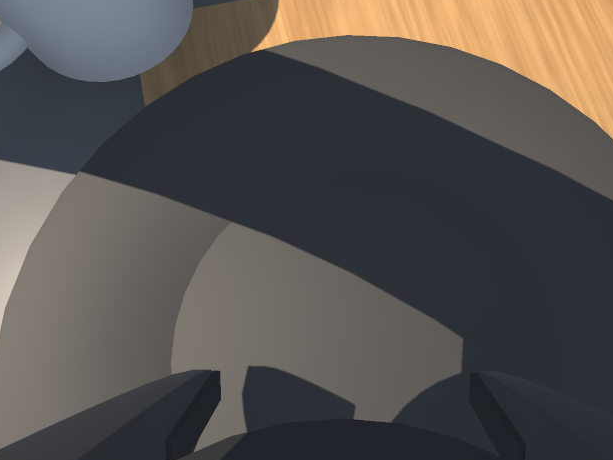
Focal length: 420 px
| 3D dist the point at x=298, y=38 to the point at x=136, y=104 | 73 mm |
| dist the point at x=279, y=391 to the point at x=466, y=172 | 104 mm |
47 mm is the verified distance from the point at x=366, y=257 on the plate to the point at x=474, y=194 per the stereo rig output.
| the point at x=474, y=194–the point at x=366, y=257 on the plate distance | 47 mm |
